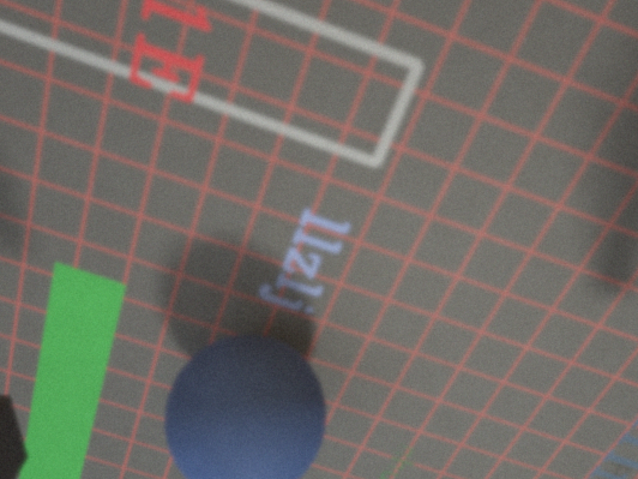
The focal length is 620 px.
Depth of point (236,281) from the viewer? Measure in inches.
4.1
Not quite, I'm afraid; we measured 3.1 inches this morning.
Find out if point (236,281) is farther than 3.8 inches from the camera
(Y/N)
N
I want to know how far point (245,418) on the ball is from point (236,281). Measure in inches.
0.7
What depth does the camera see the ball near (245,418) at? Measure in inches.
2.6
